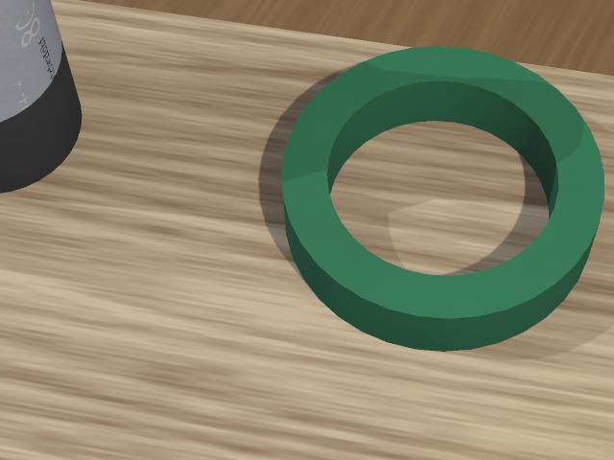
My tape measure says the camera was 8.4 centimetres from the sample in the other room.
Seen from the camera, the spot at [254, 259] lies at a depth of 45.8 centimetres.
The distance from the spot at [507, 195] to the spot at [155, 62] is 13.9 centimetres.
